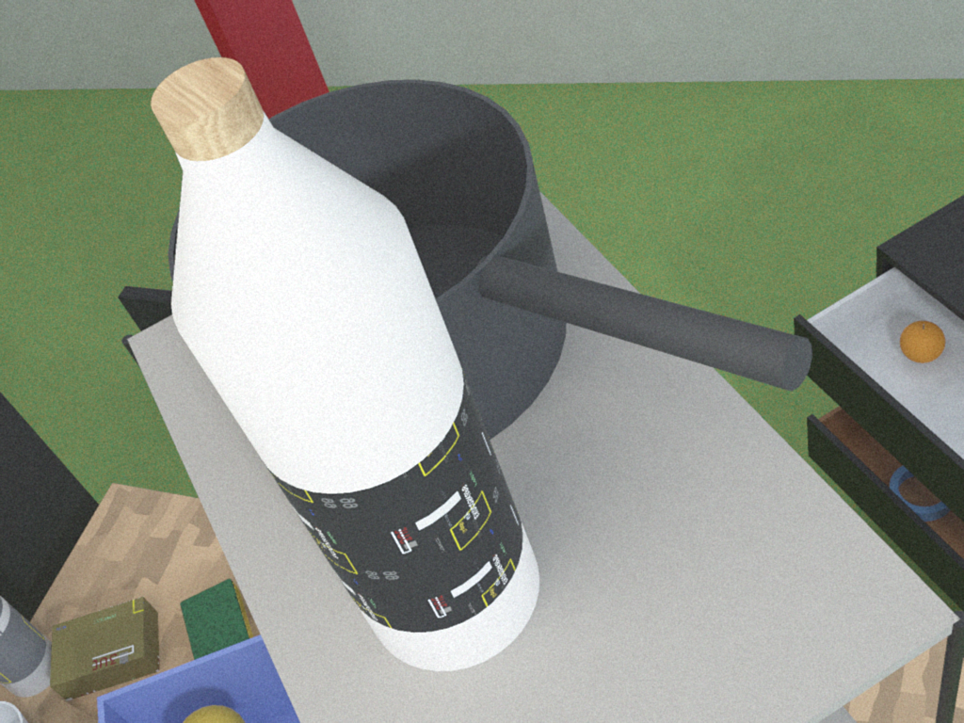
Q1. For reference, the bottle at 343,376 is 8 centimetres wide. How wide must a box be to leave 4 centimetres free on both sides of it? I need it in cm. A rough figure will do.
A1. 16 centimetres

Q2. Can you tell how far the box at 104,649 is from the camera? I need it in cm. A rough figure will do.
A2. around 137 centimetres

